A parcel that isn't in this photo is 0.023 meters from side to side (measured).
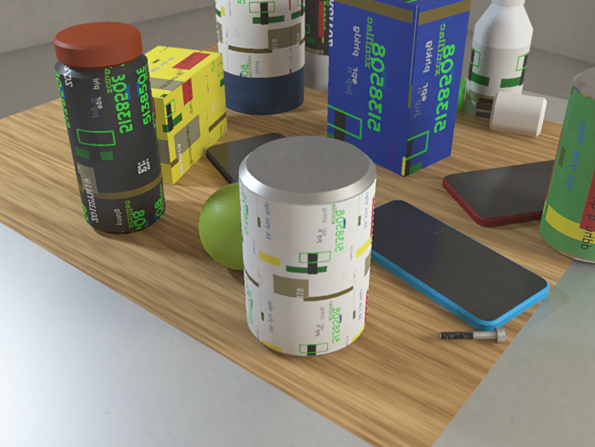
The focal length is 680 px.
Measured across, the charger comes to 0.036 meters.
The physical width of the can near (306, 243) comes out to 0.07 meters.
